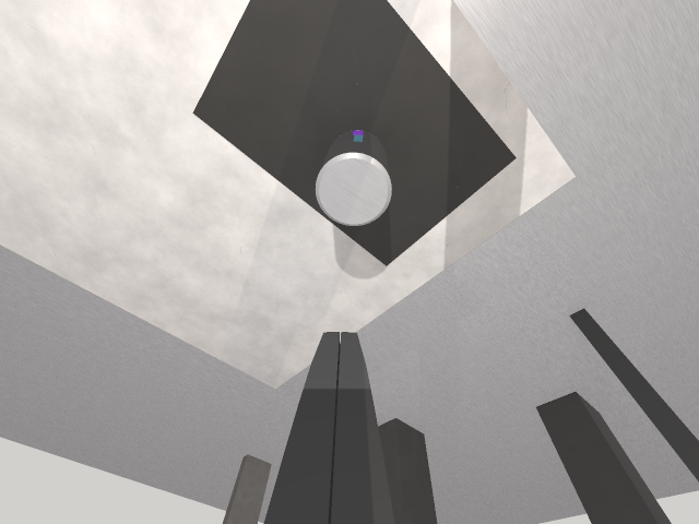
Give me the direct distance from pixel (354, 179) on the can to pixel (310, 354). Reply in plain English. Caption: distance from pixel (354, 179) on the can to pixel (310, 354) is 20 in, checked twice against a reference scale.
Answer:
I'll go with the given 20 in.
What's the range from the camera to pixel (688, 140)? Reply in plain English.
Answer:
That's 53.7 in.
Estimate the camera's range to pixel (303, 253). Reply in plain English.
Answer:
22 in.
